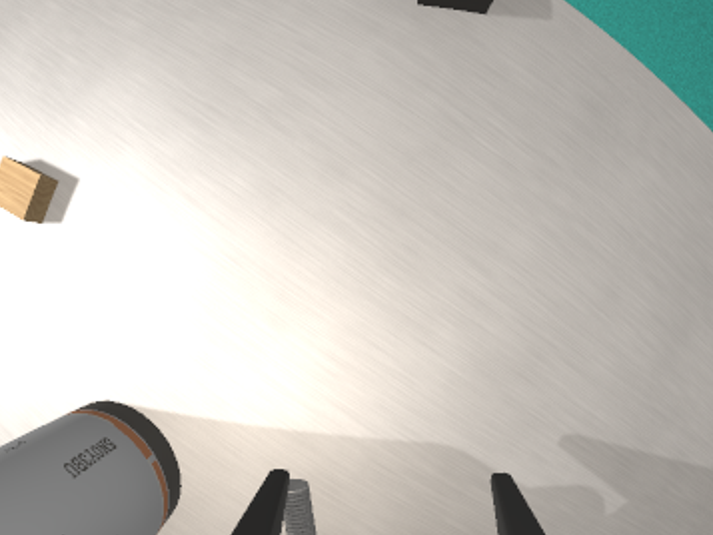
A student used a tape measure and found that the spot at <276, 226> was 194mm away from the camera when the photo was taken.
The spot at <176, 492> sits 184mm from the camera.
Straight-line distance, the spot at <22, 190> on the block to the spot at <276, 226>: 126mm.
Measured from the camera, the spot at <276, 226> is 194mm away.
